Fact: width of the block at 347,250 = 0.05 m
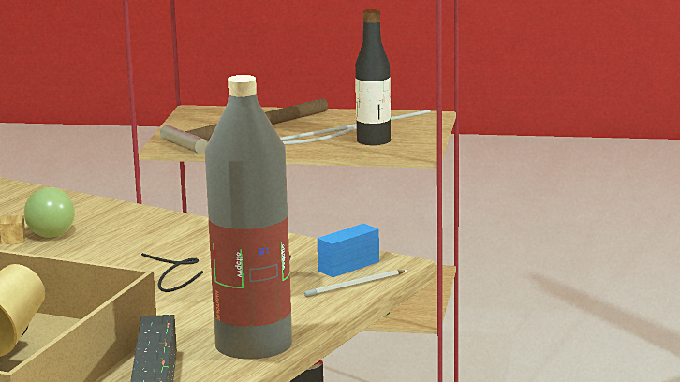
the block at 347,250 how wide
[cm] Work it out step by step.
Real size = 5.0 cm (given)
Answer: 5.0 cm
